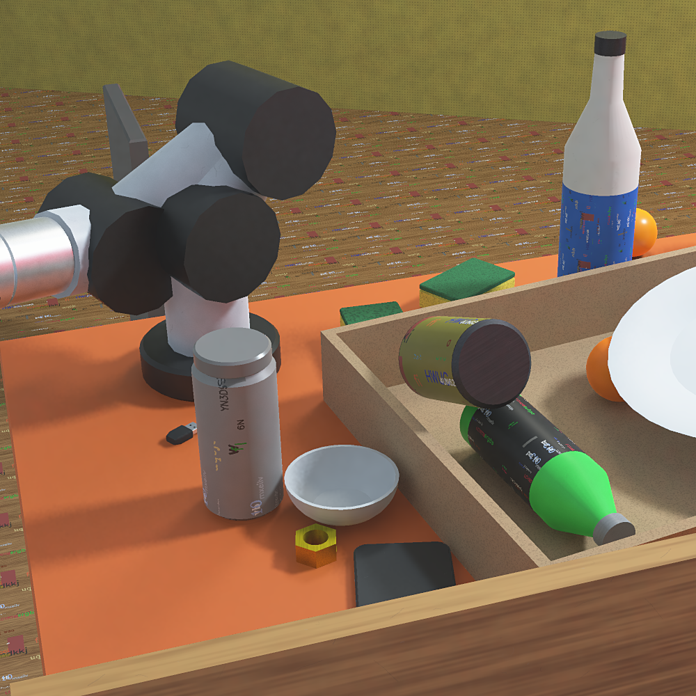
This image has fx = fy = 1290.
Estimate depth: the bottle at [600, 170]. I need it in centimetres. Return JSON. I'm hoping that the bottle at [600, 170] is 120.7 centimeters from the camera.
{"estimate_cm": 127.4}
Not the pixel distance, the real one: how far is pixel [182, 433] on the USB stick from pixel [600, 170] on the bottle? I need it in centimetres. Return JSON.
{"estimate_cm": 48.3}
